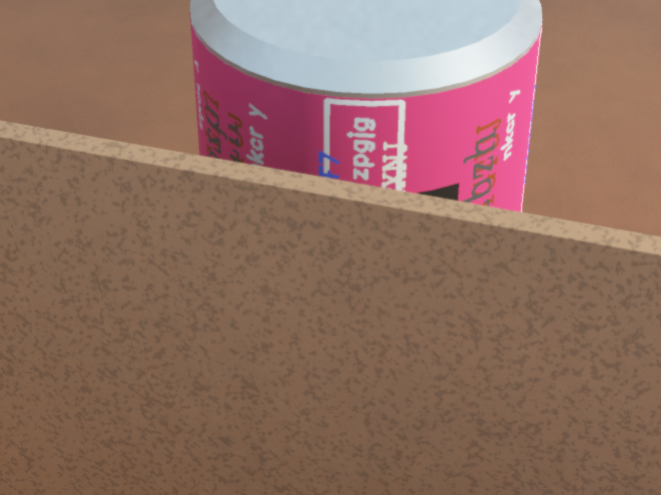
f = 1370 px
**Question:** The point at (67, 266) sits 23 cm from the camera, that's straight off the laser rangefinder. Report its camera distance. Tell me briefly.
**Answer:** 23 cm from the camera.

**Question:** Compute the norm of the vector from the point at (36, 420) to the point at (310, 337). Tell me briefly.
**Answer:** 6.3 cm

